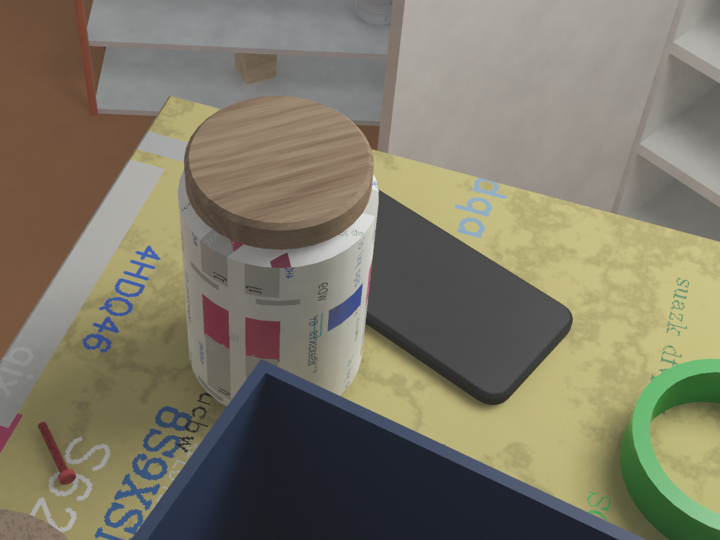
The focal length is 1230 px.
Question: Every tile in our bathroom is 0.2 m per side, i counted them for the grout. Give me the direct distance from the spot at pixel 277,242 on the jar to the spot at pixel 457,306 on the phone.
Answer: 0.157 m

